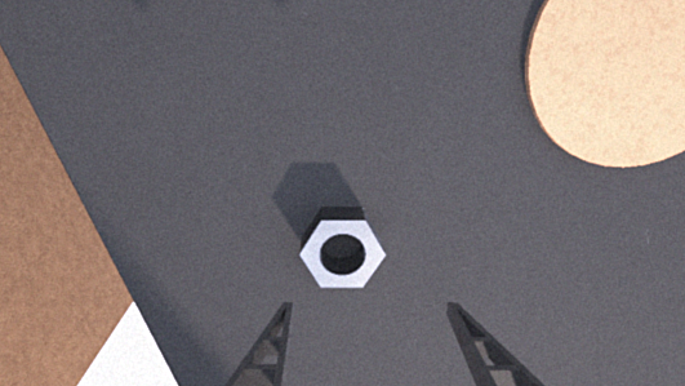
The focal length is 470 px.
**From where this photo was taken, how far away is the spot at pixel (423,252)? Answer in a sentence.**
Seen from the camera, the spot at pixel (423,252) lies at a depth of 22.4 cm.

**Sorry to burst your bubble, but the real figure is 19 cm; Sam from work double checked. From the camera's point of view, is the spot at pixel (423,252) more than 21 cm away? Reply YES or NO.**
NO

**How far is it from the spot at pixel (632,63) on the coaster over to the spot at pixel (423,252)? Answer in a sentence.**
Measured in 3D, the distance from the spot at pixel (632,63) on the coaster to the spot at pixel (423,252) is 9.7 cm.

